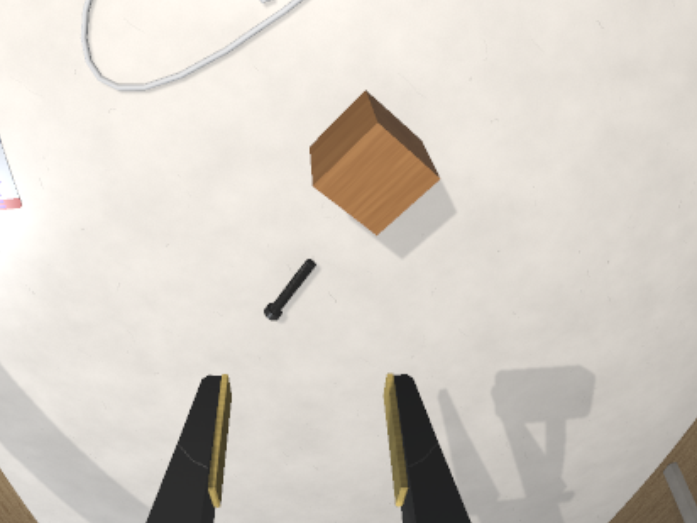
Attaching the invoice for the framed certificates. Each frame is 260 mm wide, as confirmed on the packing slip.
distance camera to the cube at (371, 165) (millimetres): 281
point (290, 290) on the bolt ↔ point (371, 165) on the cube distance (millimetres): 129
